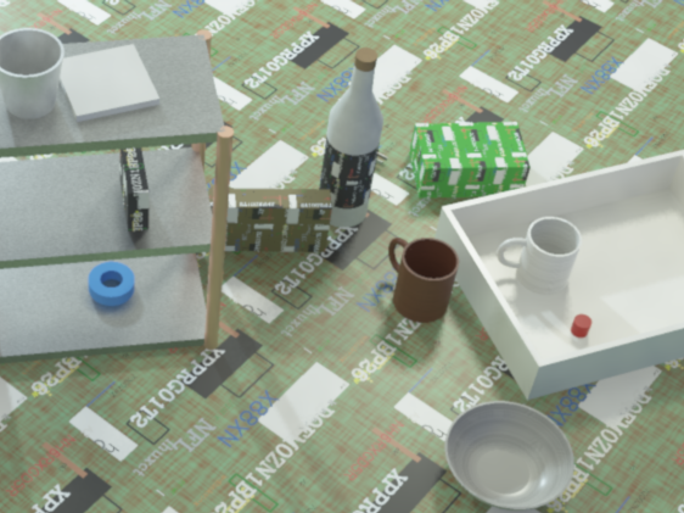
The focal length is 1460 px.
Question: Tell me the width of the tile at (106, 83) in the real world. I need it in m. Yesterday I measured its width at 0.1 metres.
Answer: 0.1

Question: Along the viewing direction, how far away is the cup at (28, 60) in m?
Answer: 1.68

